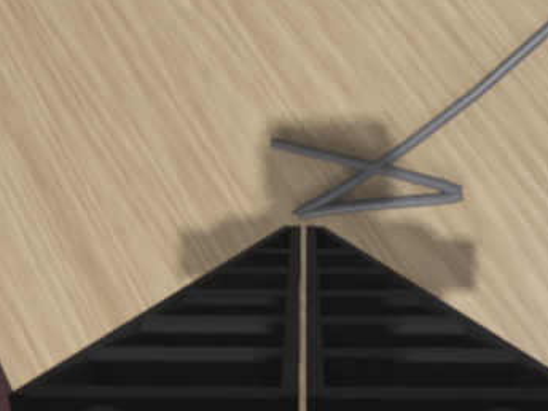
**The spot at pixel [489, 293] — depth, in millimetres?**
302 mm.

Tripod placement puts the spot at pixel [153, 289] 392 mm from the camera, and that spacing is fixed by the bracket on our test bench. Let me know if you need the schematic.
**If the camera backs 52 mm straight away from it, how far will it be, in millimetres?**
444 mm.

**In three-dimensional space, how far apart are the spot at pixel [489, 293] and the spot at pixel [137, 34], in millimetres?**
229 mm.

